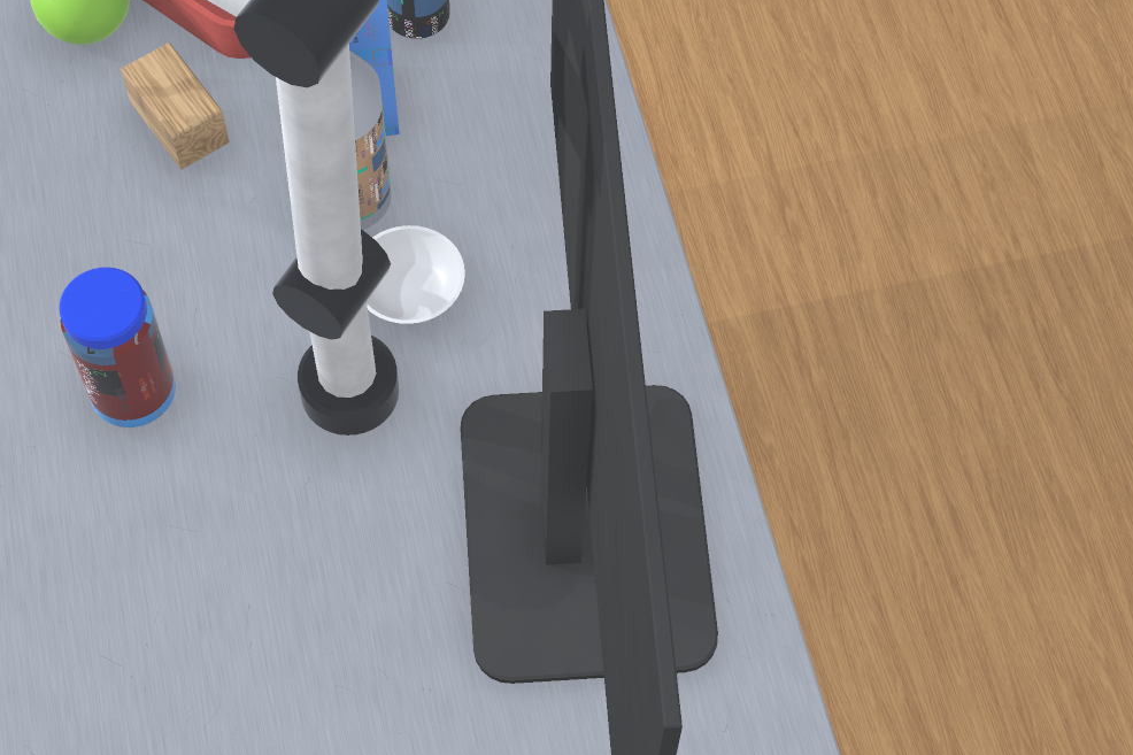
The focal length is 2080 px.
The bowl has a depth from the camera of 1.59 m.
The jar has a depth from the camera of 1.43 m.
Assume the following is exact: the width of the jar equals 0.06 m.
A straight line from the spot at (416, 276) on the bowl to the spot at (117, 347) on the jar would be 0.25 m long.
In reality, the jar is 0.06 m wide.
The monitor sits 1.27 m from the camera.
